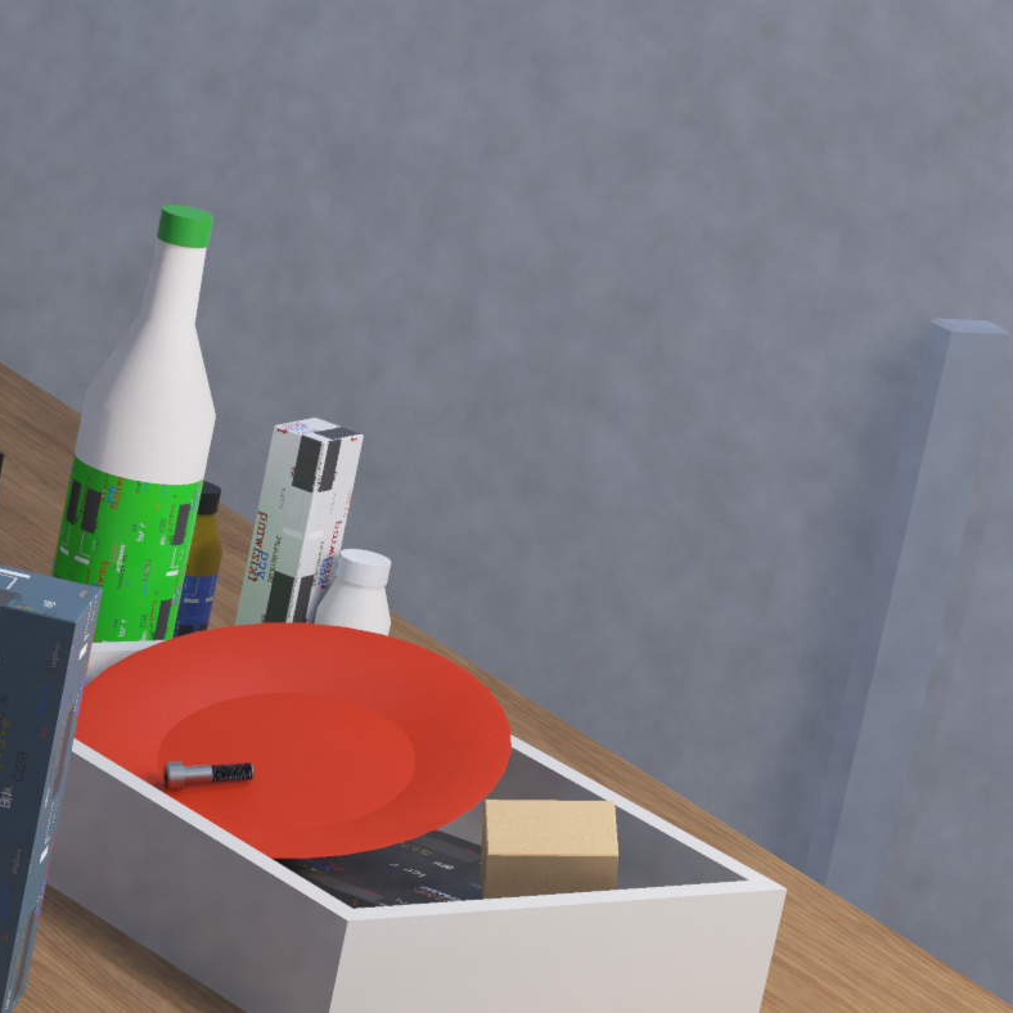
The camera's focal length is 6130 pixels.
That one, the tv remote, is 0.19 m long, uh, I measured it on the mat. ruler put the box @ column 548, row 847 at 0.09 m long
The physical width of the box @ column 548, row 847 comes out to 0.06 m.
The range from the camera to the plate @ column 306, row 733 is 4.26 m.
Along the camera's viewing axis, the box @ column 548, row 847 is 4.05 m out.
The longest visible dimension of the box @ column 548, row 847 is 0.09 m.
